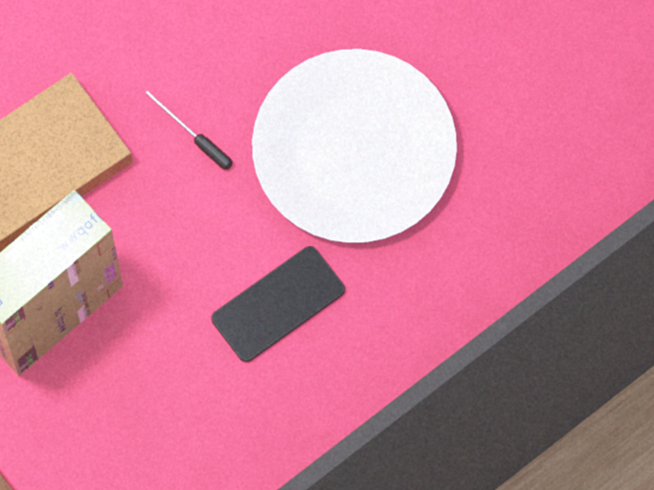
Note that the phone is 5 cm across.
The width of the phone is 5 cm.
